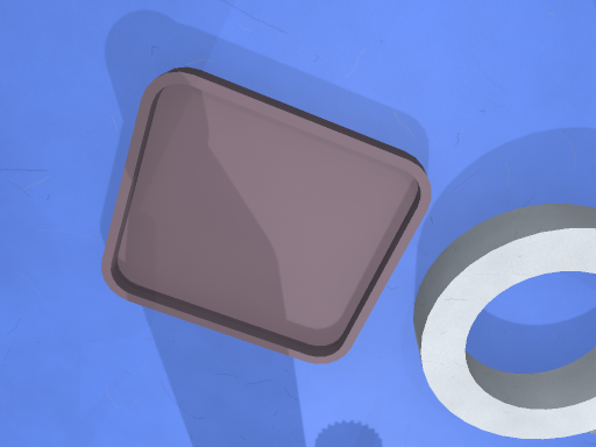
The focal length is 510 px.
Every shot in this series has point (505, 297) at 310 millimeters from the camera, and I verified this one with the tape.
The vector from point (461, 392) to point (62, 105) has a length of 279 millimeters.
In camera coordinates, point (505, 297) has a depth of 310 millimeters.
